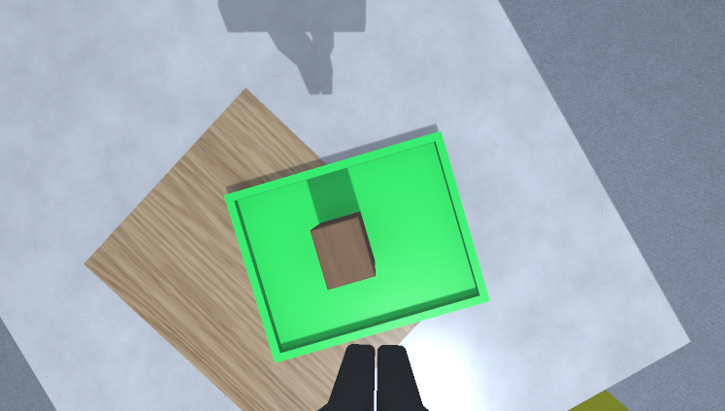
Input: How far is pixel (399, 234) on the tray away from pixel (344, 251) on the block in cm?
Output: 7.4cm
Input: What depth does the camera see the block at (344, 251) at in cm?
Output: 27.2cm
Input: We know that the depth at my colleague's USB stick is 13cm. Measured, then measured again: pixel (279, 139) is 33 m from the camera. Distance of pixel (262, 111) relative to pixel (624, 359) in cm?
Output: 39.3cm
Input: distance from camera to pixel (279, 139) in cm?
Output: Roughly 33.1cm. The 33 m figure must have the wrong number or unit.
